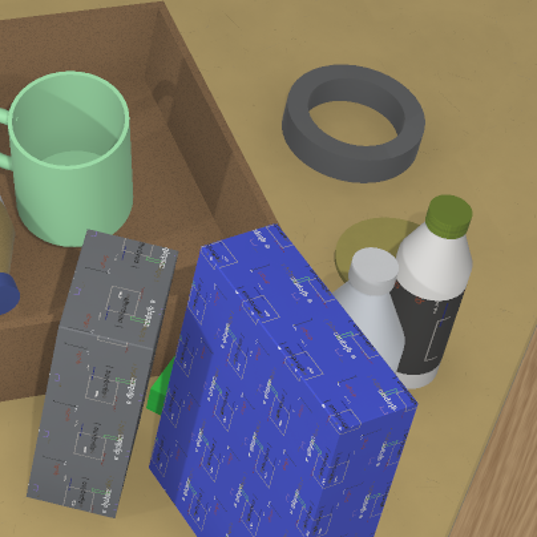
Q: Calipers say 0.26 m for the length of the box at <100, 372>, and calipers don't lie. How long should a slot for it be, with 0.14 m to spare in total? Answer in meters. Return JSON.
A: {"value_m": 0.4}
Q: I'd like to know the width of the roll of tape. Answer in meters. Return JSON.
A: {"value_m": 0.14}
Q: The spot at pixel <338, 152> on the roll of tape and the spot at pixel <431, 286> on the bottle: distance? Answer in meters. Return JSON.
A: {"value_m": 0.31}
